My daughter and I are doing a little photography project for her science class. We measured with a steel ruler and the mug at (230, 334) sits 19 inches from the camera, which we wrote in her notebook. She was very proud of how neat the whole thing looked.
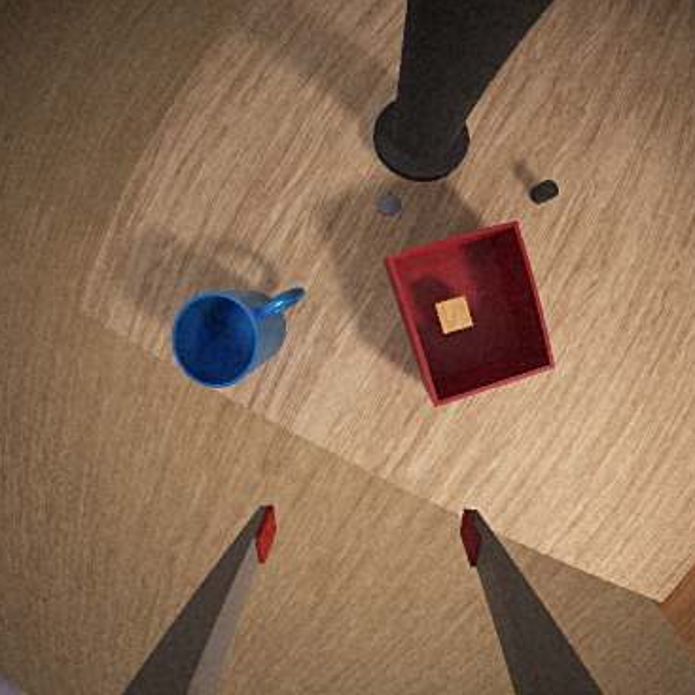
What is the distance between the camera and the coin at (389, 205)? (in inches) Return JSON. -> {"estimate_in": 17.8}
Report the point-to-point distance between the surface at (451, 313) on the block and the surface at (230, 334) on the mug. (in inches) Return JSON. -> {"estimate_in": 10.7}
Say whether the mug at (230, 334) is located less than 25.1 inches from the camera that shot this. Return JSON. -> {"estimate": true}
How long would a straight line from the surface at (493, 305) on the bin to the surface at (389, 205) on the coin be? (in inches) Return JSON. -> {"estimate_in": 6.9}
